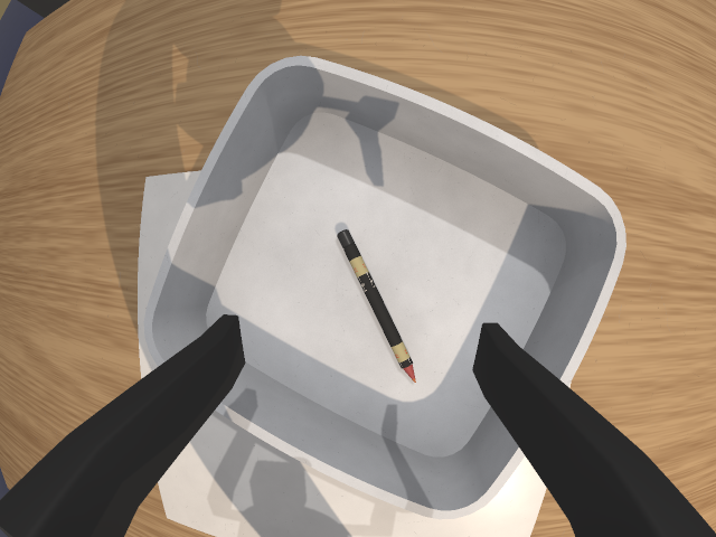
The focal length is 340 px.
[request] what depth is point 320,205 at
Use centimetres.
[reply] Approximately 23.6 centimetres.
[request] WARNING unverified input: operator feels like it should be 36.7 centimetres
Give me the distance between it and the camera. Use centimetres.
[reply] Around 23.6 centimetres.
